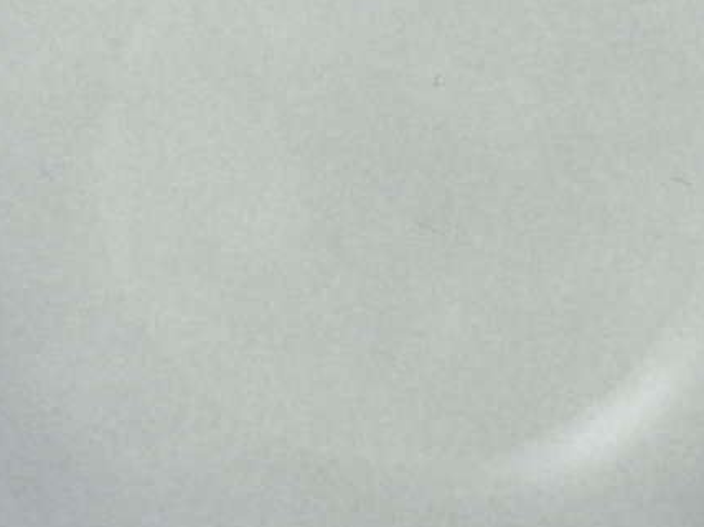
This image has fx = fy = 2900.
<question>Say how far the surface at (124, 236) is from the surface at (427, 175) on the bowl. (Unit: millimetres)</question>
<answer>33</answer>
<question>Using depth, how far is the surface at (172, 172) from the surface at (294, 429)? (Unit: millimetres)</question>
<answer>31</answer>
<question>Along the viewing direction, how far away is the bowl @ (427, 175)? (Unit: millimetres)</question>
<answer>307</answer>
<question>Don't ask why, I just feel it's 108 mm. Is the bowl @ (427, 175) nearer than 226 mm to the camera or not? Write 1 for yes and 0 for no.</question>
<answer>0</answer>
